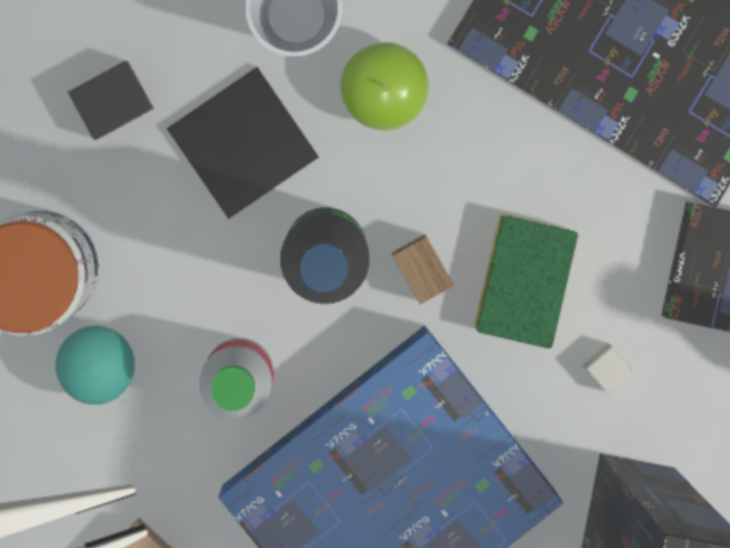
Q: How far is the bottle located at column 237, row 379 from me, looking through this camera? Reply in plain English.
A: The bottle located at column 237, row 379 has a depth from the camera of 1.52 meters.
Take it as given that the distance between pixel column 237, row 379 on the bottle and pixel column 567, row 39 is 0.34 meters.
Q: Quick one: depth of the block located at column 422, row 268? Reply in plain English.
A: In camera coordinates, the block located at column 422, row 268 has a depth of 1.57 meters.
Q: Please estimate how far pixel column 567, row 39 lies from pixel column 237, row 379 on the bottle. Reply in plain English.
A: Measured in 3D, the distance from pixel column 237, row 379 on the bottle to pixel column 567, row 39 is 0.34 meters.
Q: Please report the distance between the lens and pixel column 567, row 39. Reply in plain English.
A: The camera depth at pixel column 567, row 39 is 1.58 meters.
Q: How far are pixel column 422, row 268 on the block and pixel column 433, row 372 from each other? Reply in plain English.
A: Measured point to point, pixel column 422, row 268 on the block and pixel column 433, row 372 are 0.07 meters apart.
